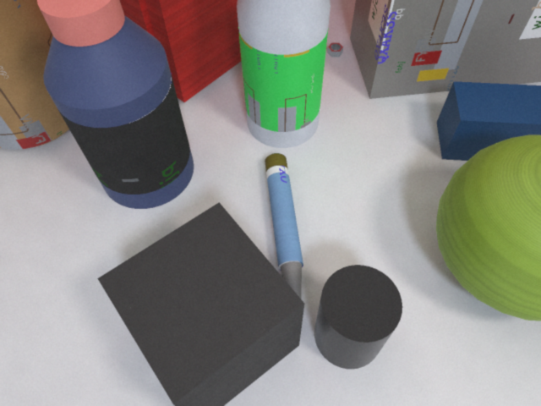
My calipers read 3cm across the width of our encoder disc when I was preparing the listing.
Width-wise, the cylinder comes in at 3cm.
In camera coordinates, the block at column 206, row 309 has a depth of 16.9cm.
